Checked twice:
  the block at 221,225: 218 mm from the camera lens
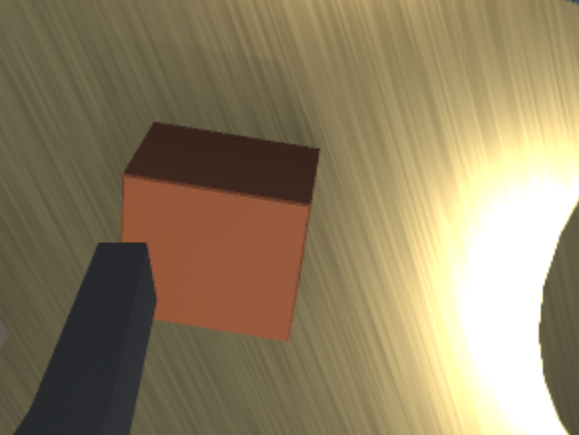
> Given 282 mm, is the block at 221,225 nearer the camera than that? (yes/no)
Yes.
